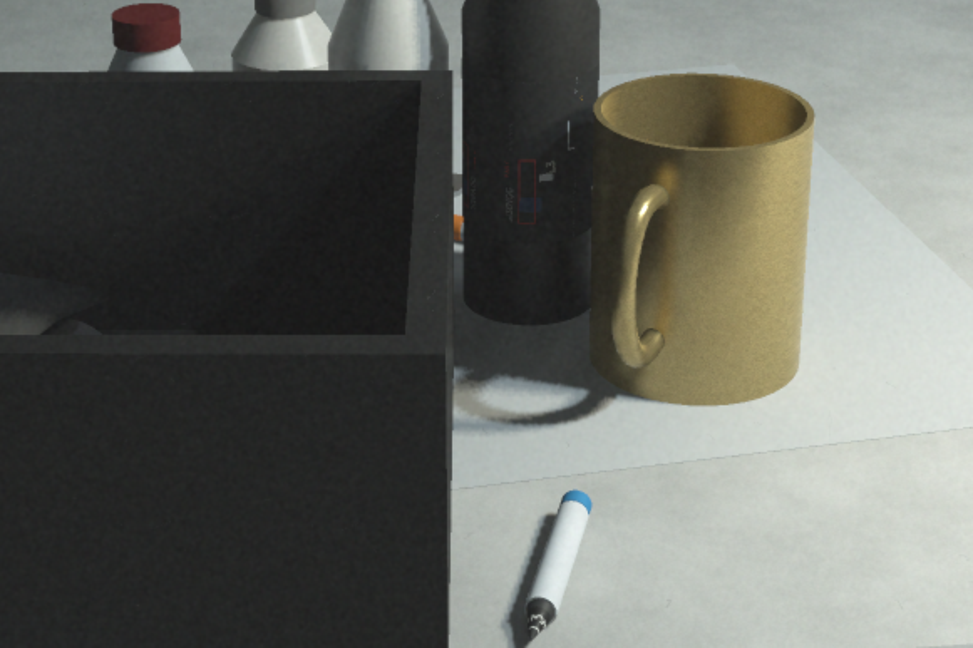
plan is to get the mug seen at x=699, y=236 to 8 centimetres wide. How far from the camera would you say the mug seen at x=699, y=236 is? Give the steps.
True span ≈ 8.7 cm
Edges: (592, 232), (806, 246)
Apparent span = √((806 − 592)² + (246 − 232)²) = 214 px
Focal length ≈ 2080 px
Depth = focal length × true span ÷ apparent span = 2080 × 8.7 ÷ 214 = 84.6 cm
